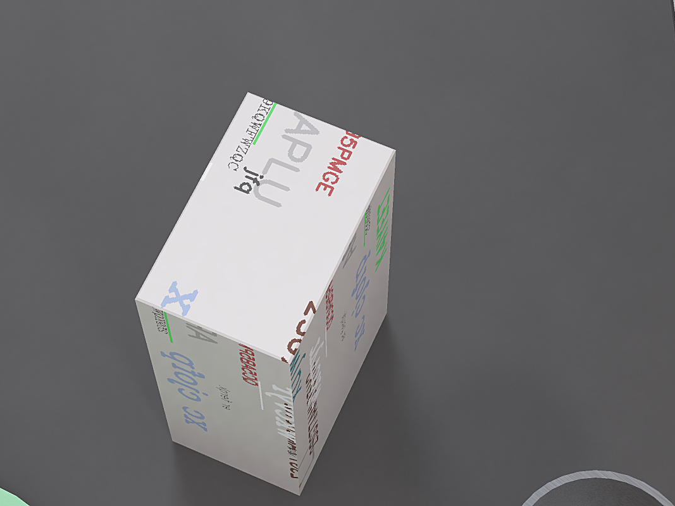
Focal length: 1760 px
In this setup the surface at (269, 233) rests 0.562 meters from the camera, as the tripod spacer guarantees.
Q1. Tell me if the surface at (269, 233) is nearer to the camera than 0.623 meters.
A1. Yes

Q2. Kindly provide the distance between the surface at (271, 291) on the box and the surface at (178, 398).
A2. 0.088 meters

